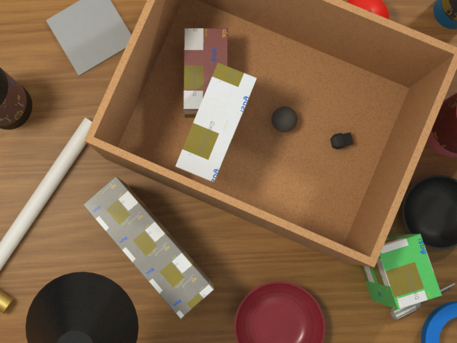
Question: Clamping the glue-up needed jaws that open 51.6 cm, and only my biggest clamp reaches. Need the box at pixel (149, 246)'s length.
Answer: 20.2 cm

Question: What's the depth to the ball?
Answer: 115.6 cm

